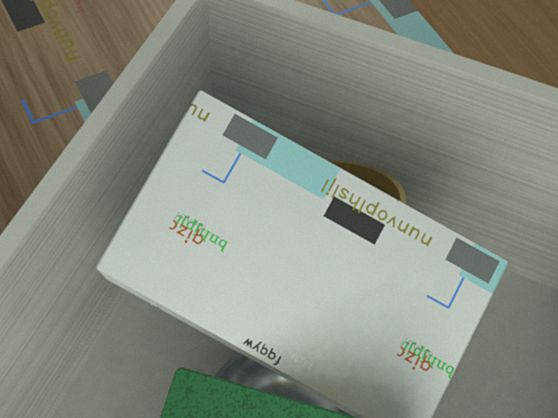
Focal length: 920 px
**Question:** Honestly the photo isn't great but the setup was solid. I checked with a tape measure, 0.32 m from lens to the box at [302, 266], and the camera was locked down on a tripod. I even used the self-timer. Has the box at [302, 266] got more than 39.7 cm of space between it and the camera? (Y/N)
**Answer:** N

